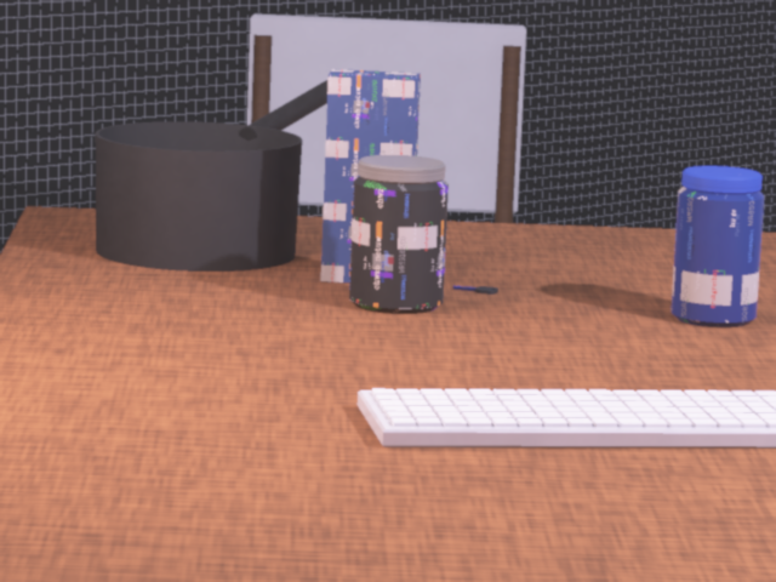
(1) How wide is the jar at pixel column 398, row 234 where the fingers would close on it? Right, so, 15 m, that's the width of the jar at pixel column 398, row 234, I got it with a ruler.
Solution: That 15 m doesn't fit this picture. I'd estimate 0.08 m.
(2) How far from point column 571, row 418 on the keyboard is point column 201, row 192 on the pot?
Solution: approx. 0.7 m
